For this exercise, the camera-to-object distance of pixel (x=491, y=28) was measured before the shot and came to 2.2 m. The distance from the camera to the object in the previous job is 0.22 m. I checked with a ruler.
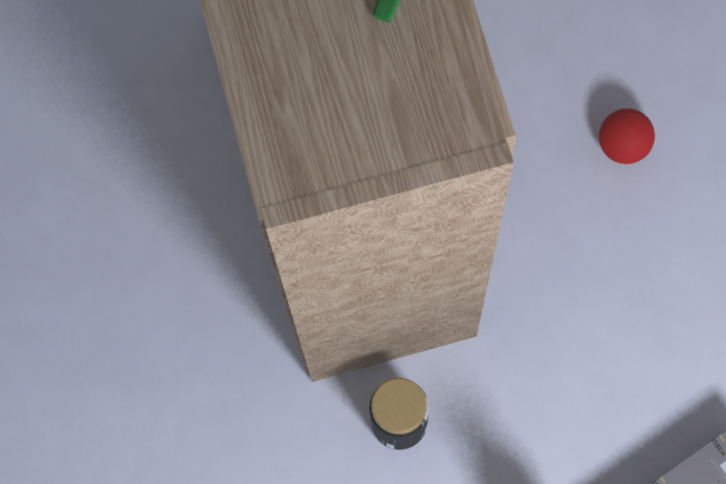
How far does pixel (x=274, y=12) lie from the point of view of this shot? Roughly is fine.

1.4 m

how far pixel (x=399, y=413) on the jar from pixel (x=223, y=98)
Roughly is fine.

0.5 m

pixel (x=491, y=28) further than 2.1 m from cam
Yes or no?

yes

